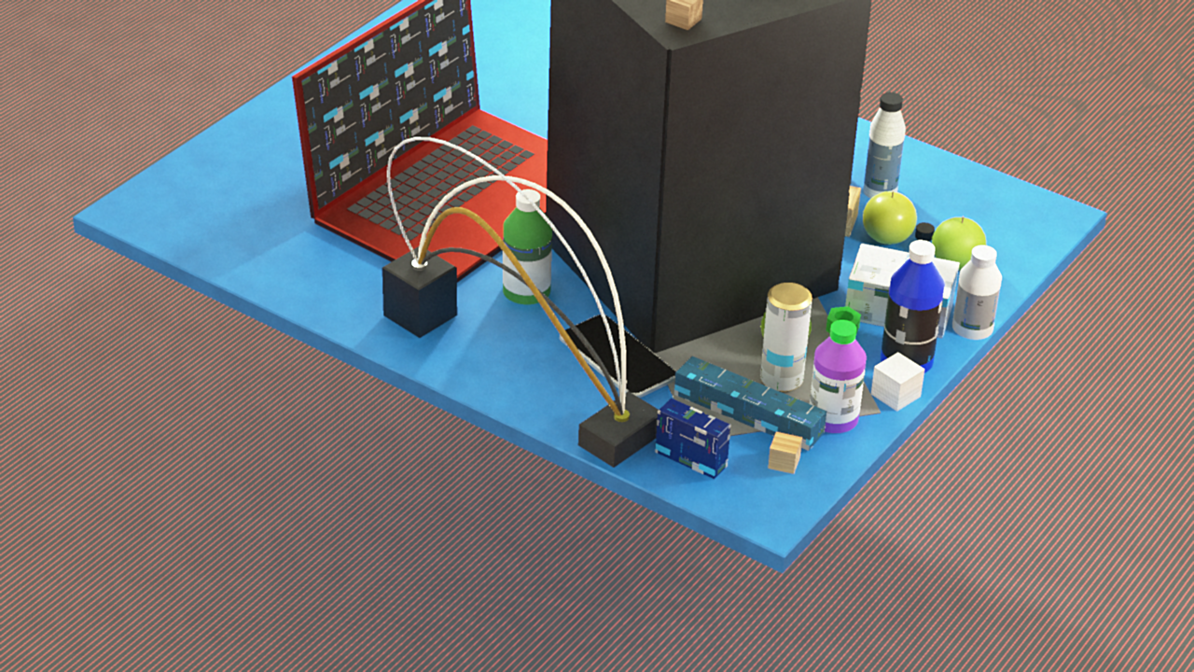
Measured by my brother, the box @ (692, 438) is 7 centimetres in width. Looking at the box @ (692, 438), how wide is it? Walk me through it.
Physical span ≈ 7.0 cm (from the question)
Answer: 7.0 cm
